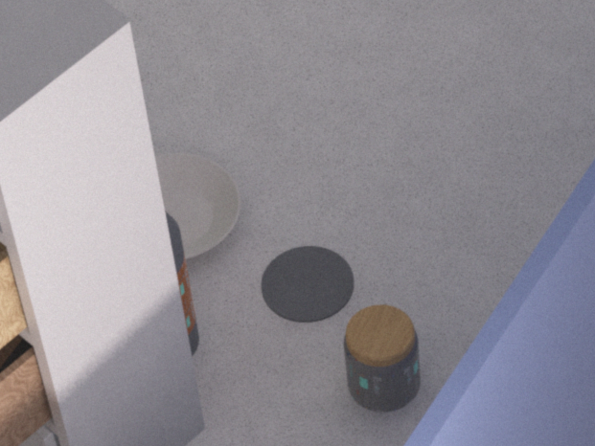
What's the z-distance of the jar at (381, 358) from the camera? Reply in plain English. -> Along the camera's viewing axis, the jar at (381, 358) is 2.56 metres out.
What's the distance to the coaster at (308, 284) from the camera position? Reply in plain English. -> Along the camera's viewing axis, the coaster at (308, 284) is 2.74 metres out.
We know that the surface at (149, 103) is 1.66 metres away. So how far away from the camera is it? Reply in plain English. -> The distance from the camera to the surface at (149, 103) is 1.66 metres.
